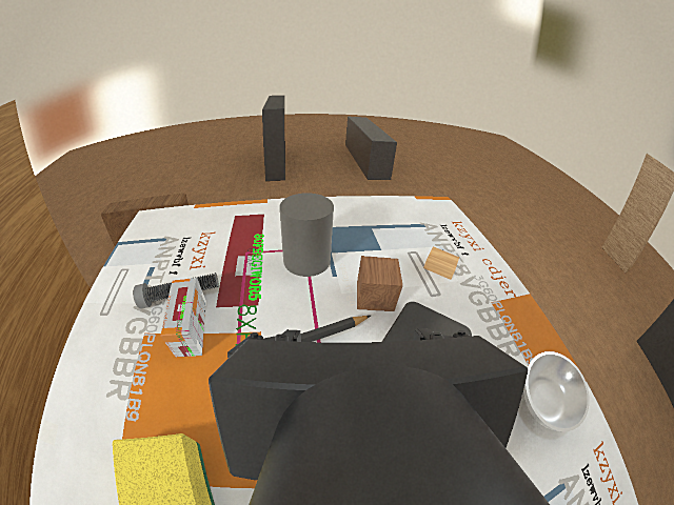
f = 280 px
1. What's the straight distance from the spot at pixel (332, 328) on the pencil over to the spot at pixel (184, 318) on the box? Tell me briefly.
Looks like 12.3cm.
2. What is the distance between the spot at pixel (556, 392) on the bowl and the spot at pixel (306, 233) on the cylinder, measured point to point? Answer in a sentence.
That's roughly 28.8cm.
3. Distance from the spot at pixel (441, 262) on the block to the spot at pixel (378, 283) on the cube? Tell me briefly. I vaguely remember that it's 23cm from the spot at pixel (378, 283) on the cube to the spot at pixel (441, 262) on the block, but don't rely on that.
Estimated: 10.4cm.
